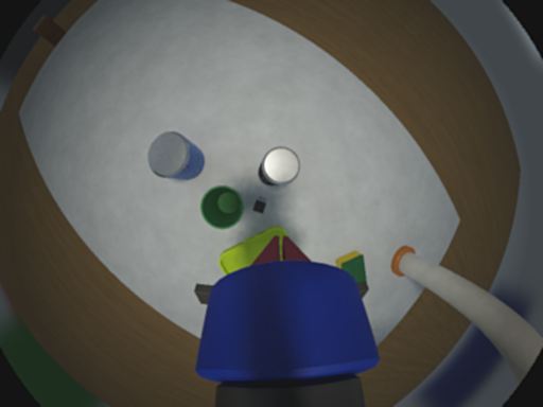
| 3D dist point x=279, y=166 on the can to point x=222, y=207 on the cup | 0.174 m |
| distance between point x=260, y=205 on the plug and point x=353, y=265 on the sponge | 0.246 m |
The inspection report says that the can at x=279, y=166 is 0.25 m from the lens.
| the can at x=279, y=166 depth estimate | 0.25 m |
